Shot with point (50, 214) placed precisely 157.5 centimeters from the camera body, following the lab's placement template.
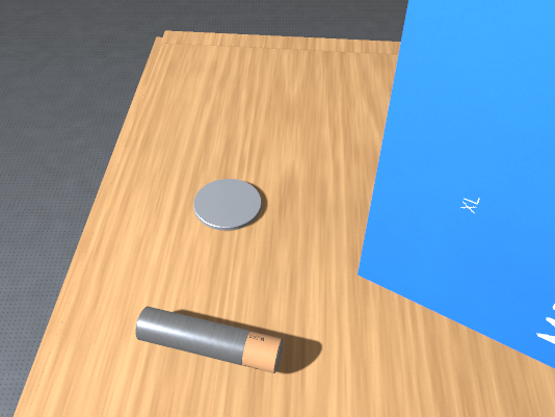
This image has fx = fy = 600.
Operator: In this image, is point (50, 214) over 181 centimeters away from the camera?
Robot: no
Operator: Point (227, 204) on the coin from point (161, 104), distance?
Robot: 6 centimeters
